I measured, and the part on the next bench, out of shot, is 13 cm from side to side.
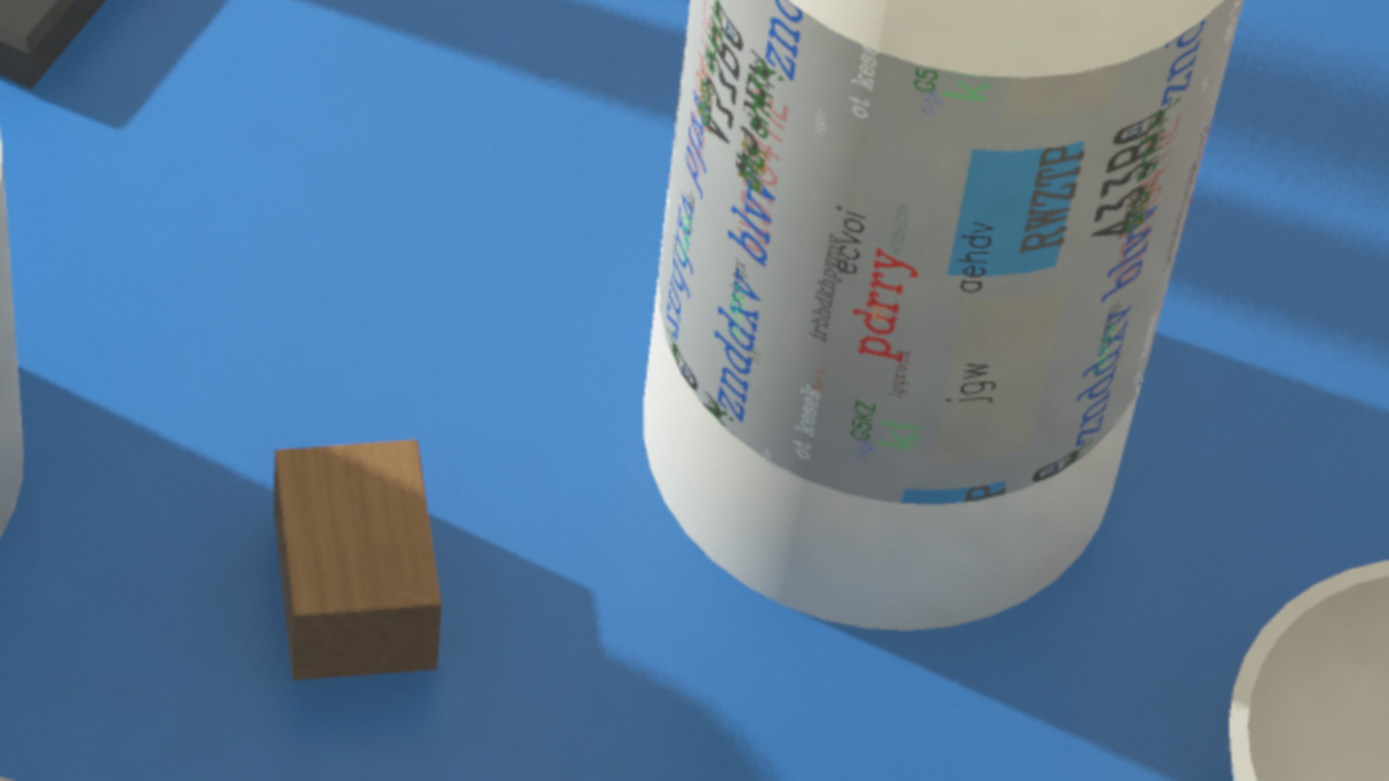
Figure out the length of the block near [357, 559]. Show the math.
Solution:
Depth ~ 76.2 cm
Endpoints: (348, 446), (366, 673)
Apparent size = sqrt((366 - 348)**2 + (673 - 446)**2) = 228 px
Focal length ~ 4250 px
True size = depth * apparent size / focal length = 76.2 * 228 / 4250 = 4.1 cm
